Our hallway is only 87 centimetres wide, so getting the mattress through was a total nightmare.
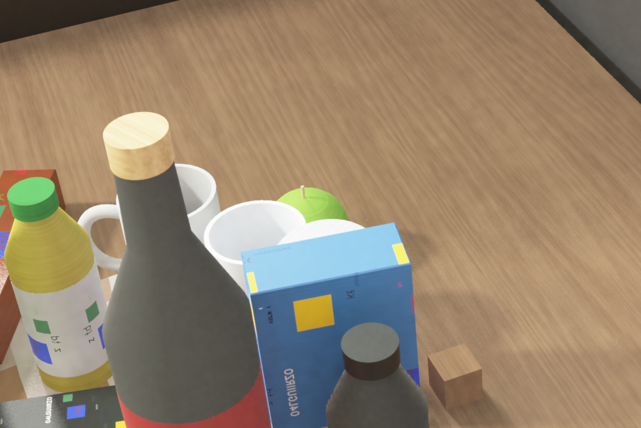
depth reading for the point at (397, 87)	118 centimetres
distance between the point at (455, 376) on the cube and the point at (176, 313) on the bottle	27 centimetres
